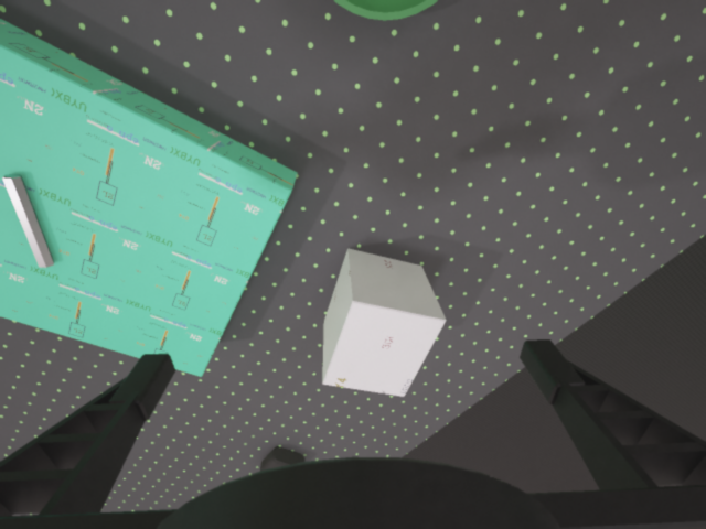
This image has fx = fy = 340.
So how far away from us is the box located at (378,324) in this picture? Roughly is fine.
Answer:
around 21 centimetres
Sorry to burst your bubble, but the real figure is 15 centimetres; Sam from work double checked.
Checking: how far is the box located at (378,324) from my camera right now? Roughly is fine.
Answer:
15 centimetres
